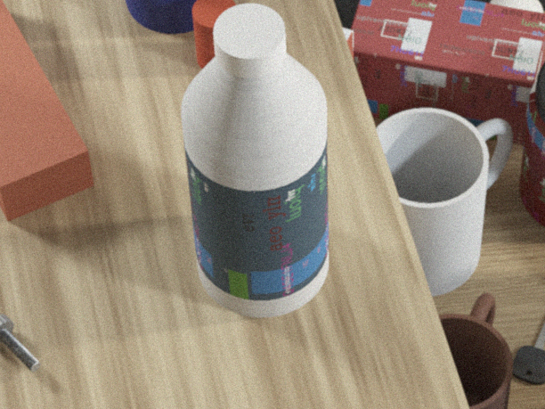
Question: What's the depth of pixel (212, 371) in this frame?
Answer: 959 mm

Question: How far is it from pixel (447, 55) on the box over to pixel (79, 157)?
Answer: 384 mm

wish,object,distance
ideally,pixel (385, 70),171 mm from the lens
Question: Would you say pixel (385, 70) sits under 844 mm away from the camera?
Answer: no

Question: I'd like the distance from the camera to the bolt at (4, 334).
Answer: 963 mm

